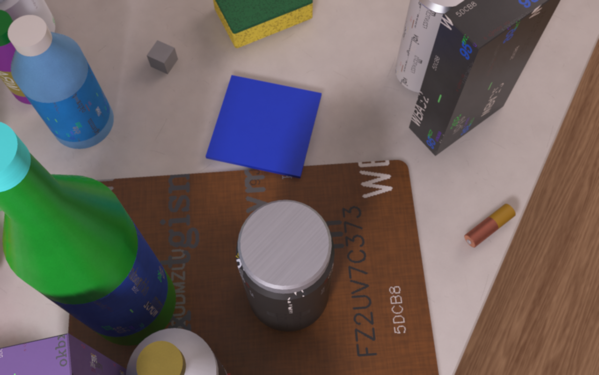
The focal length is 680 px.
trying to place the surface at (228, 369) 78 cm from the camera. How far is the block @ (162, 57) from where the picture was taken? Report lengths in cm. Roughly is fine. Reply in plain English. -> The block @ (162, 57) is at a depth of 68 cm.
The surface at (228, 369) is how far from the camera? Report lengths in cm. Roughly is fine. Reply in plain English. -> The surface at (228, 369) sits 57 cm from the camera.
